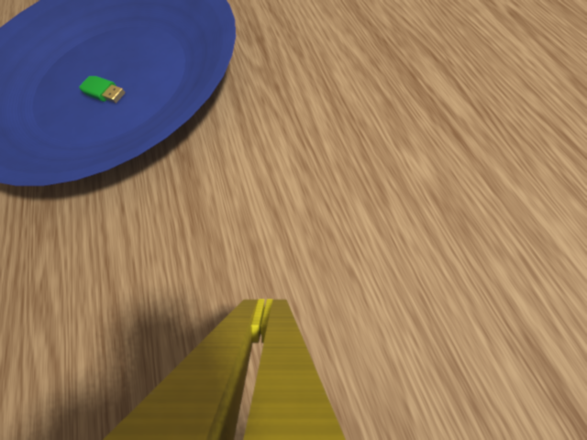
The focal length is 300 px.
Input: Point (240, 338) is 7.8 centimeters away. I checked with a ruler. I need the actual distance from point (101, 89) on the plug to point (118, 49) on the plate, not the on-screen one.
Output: 5.7 centimeters.
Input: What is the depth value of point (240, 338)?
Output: 7.8 centimeters.
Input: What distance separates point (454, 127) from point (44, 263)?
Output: 28 centimeters.
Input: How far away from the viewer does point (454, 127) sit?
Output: 19.9 centimeters.
